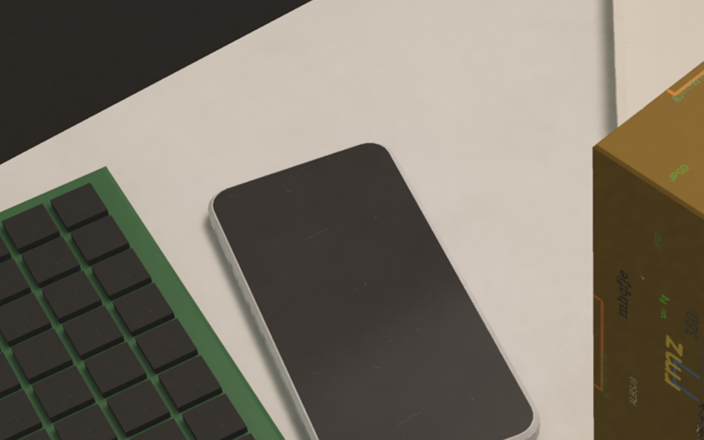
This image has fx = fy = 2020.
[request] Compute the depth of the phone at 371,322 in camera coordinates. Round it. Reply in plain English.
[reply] Estimated at 69cm.
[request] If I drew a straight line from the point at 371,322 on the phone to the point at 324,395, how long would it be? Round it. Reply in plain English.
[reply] They're about 3cm apart.
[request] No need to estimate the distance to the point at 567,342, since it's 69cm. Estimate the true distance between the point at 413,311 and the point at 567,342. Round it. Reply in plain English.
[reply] 5cm
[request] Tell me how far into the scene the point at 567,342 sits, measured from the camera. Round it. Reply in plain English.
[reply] The depth is 69cm.
